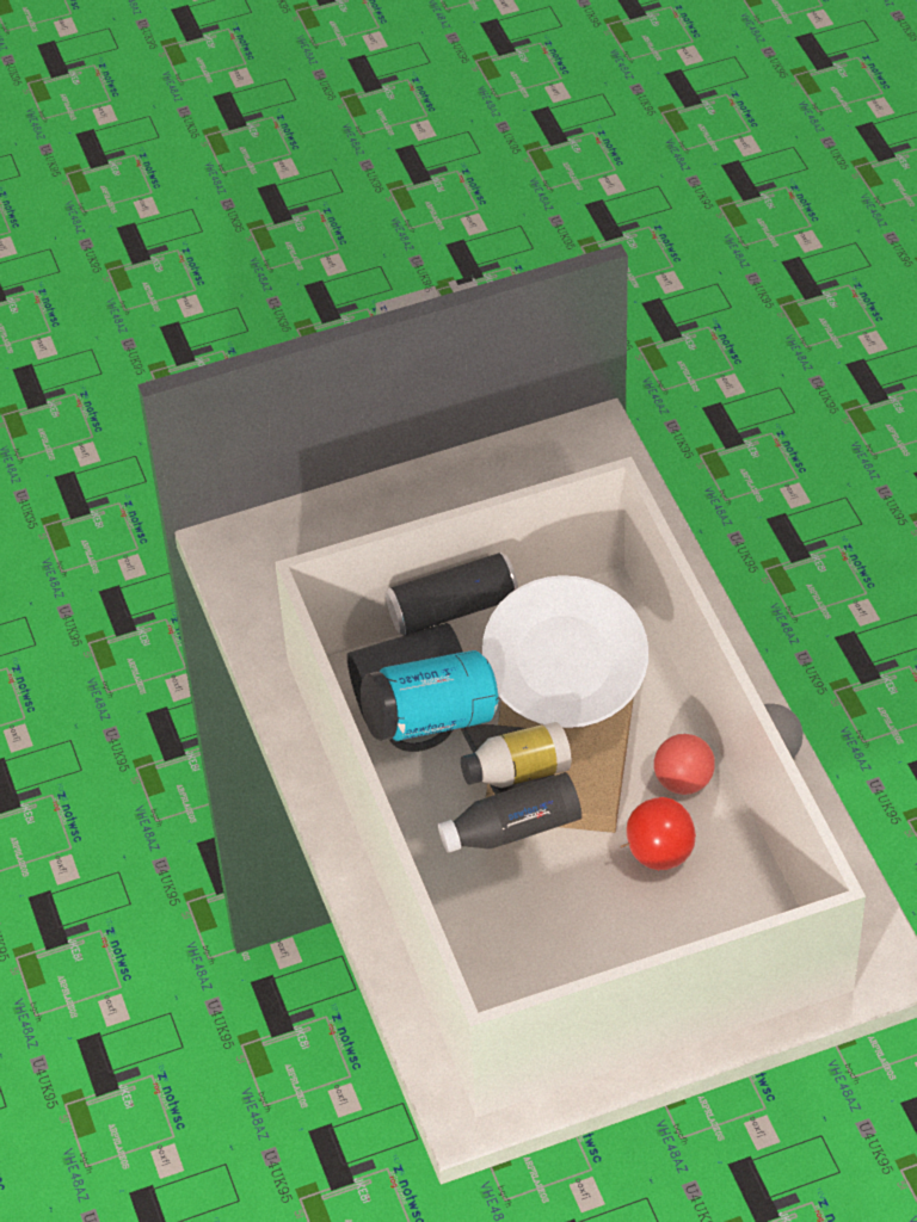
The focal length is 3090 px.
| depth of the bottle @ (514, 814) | 10 ft |
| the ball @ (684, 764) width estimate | 0.2 ft |
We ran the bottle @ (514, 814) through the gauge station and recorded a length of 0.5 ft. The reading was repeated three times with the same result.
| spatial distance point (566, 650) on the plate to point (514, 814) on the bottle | 0.8 ft |
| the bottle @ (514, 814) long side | 0.5 ft |
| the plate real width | 0.6 ft |
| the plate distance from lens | 11.3 ft |
